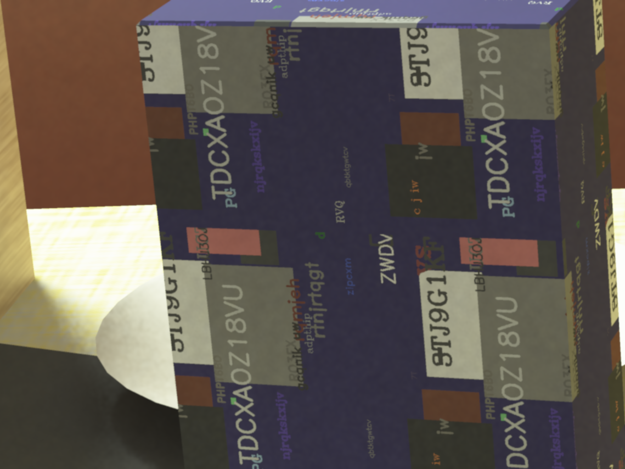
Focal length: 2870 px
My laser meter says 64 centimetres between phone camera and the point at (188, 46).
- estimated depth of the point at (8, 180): 107 centimetres
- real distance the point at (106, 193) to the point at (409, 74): 78 centimetres
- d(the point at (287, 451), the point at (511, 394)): 6 centimetres
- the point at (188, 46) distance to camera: 64 centimetres
